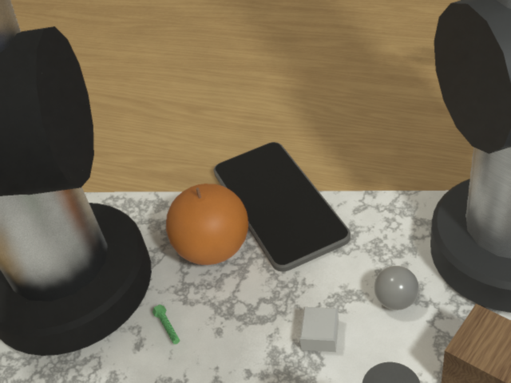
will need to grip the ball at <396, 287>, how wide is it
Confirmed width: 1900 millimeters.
About 33 millimeters, going by the photo. Is 1900 millimeters a typo?
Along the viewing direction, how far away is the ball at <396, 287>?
That's 507 millimeters.
